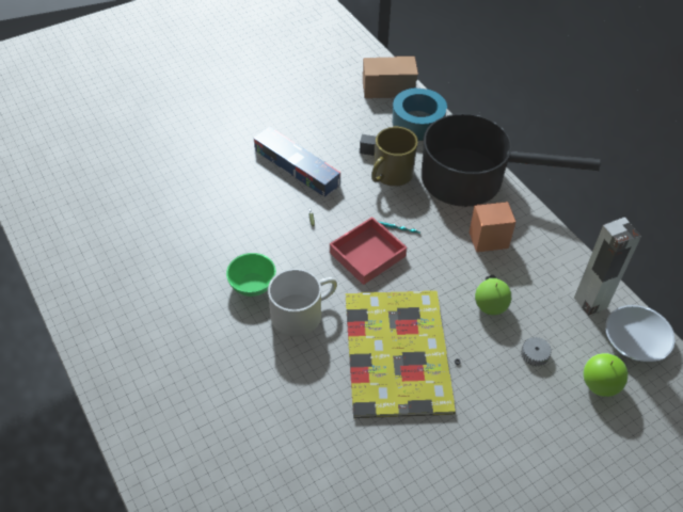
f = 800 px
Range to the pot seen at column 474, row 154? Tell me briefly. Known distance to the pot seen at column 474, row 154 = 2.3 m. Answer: 2.3 m.
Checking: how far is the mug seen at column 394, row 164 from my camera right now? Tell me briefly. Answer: The depth is 2.16 m.
